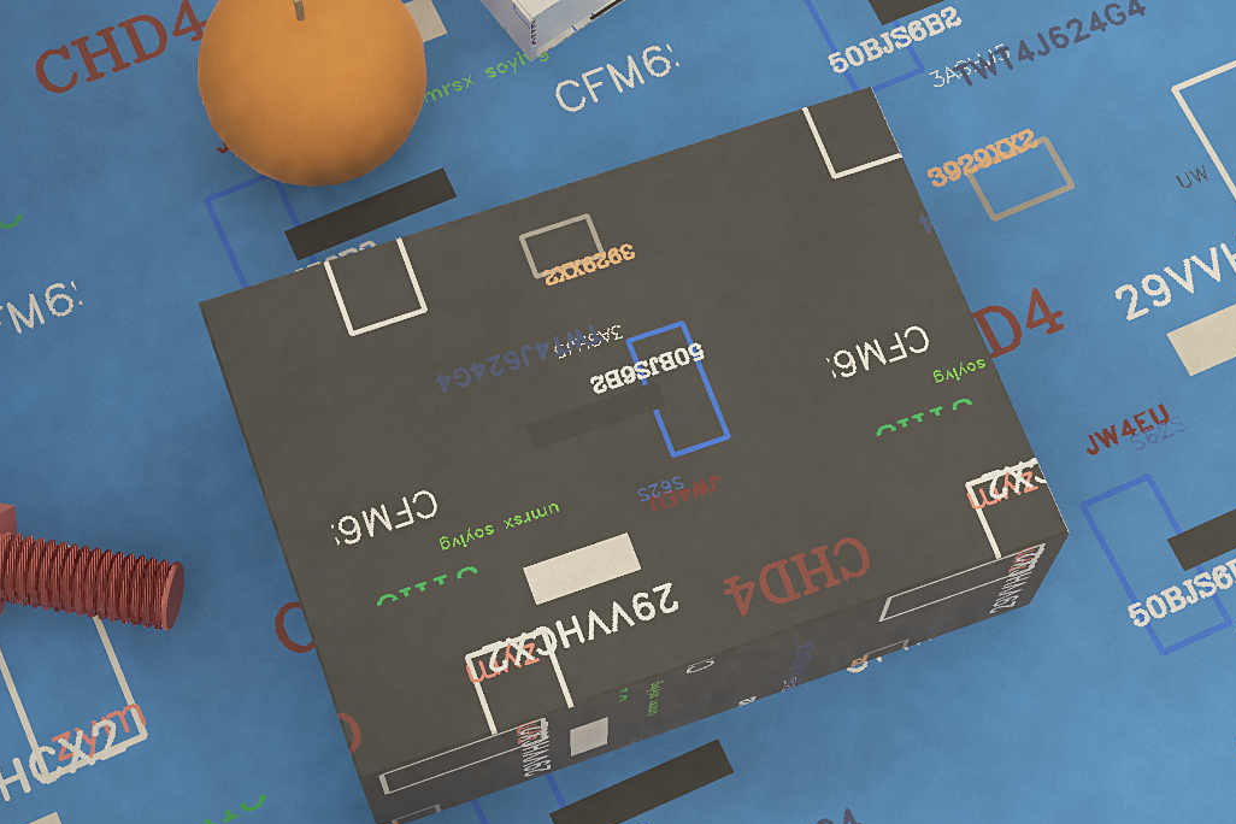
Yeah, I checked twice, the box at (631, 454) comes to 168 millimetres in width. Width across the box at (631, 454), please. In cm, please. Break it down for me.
Actual size = 16.8 cm (from the question)
Answer: 16.8 cm
